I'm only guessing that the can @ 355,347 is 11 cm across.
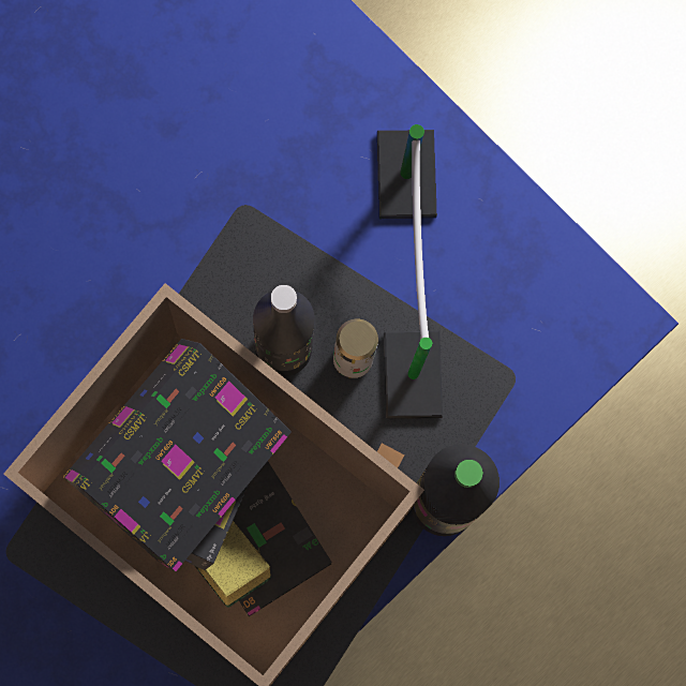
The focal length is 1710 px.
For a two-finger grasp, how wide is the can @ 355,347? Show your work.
Depth ≈ 214.4 cm
Endpoints: (336, 344), (374, 352)
Size in pixels = √((374 - 336)² + (352 - 344)²) = 39 px
Real size = depth × size in pixels / focal length = 214.4 × 39 / 1710 = 4.9 cm
